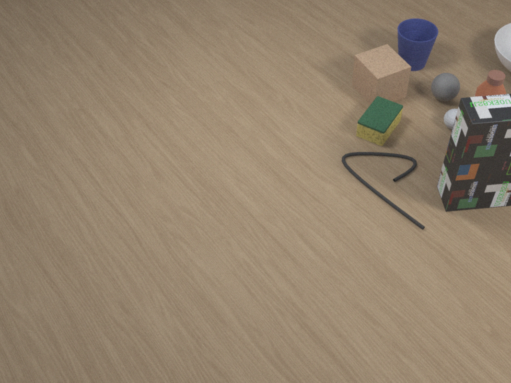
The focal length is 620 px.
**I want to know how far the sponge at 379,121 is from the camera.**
46.1 inches.

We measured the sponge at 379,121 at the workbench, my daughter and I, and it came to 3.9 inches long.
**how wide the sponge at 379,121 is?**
2.7 inches.

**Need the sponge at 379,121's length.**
3.9 inches.

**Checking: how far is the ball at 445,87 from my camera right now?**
50.5 inches.

